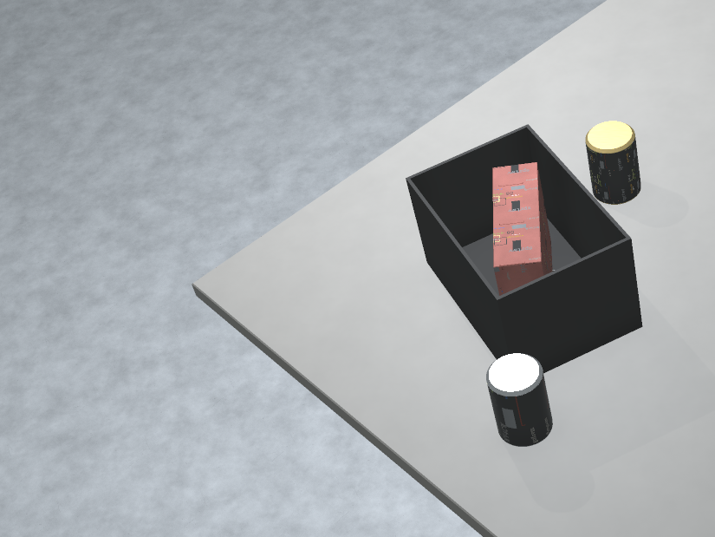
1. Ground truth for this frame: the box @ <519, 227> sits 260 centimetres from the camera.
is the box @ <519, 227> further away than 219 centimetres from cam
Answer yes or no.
yes
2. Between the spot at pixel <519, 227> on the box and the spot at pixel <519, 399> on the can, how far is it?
33 centimetres
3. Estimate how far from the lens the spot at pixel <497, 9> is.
528 centimetres
